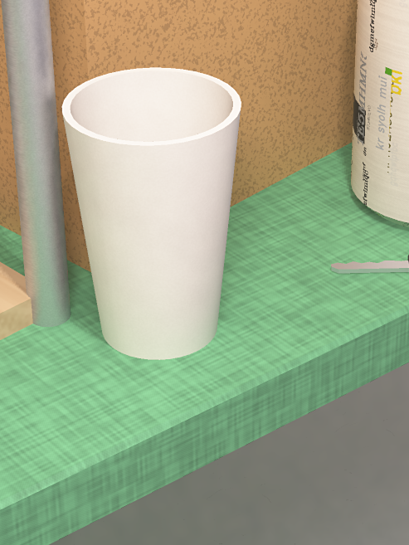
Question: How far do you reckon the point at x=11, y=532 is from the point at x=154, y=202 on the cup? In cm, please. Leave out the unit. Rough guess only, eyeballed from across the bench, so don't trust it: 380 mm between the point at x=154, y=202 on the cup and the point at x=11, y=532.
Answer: 12.9

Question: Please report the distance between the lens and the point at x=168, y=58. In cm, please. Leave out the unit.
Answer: 66.1

